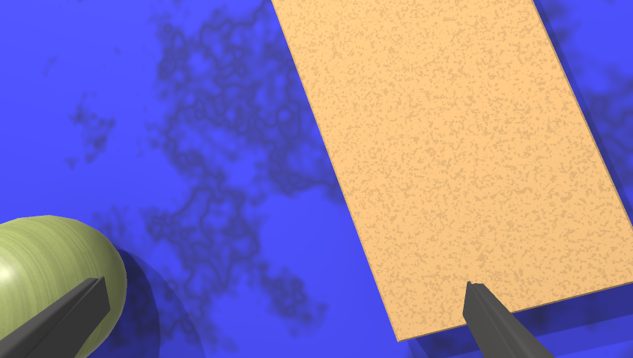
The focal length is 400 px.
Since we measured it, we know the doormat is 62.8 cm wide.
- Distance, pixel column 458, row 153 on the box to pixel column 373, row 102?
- 3.4 cm
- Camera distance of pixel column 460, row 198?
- 13 cm
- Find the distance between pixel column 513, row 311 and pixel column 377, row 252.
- 4.6 cm
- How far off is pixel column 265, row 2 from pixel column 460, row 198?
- 11.7 cm
